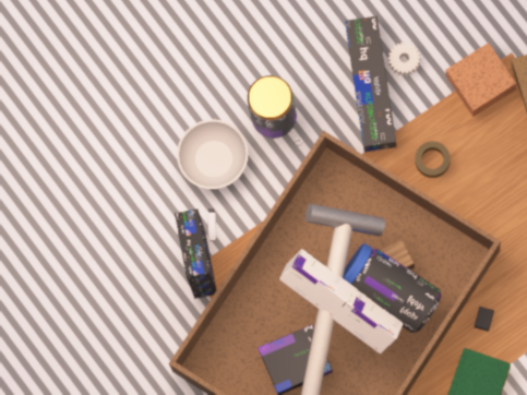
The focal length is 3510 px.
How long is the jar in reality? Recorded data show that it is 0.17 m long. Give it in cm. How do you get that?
Physical span ≈ 17.0 cm, as given
Answer: 17.0 cm
